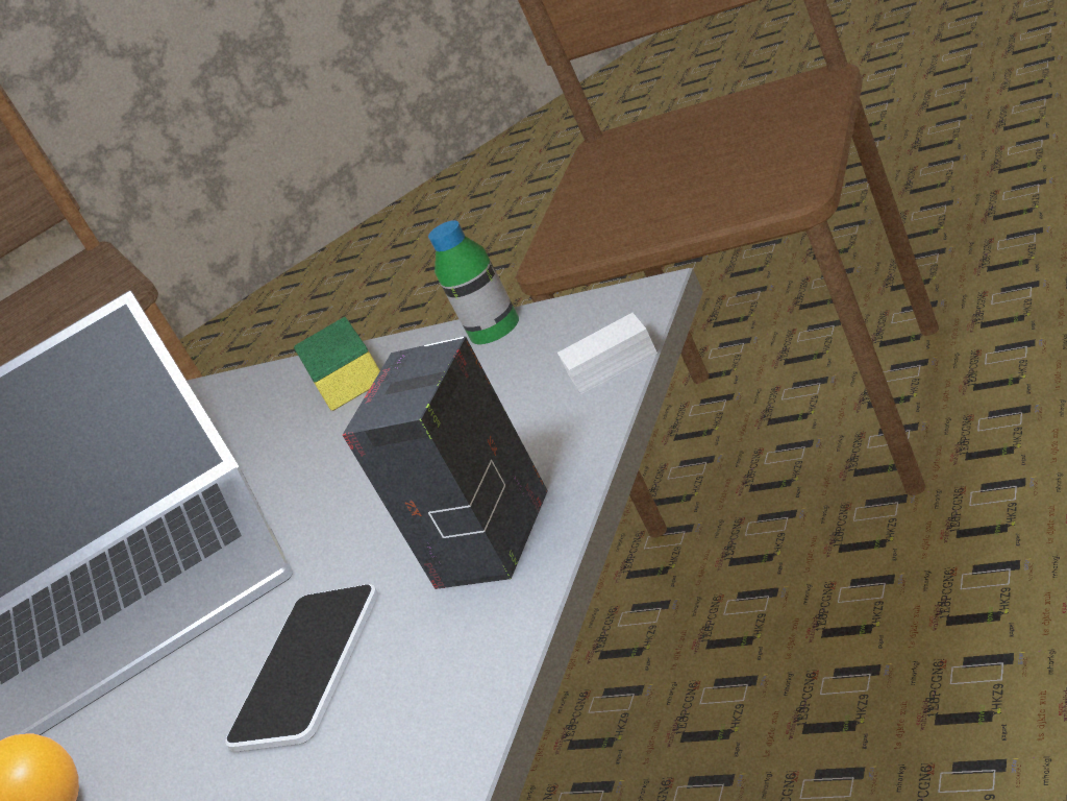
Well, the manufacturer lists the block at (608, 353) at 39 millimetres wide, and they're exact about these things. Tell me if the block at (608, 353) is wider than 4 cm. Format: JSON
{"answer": false}
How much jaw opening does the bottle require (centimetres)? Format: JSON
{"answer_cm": 4.6}
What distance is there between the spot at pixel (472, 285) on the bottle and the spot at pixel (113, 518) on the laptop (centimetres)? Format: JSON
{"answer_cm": 36.6}
